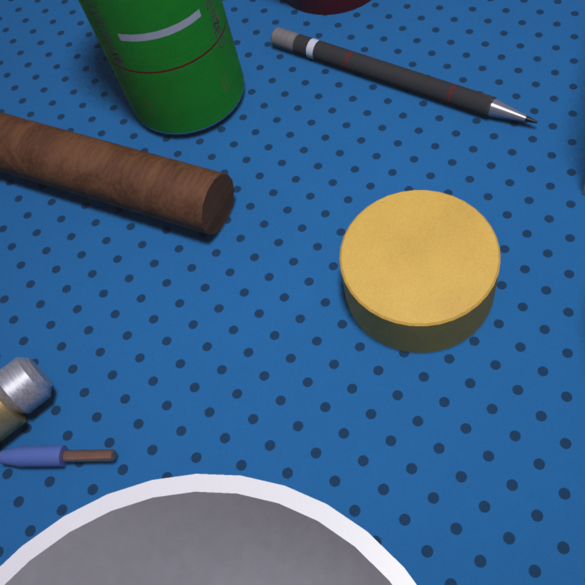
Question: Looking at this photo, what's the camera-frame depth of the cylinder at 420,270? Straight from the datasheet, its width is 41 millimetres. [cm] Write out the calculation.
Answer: Actual size ~ 4.1 cm (your figure)
Opposite edges: (341, 271), (498, 271)
Size in pixels = 498 - 341 = 157 px
Focal length ~ 700 px
Distance = focal length * actual size / size in pixels = 700 * 4.1 / 157 = 18.3 cm
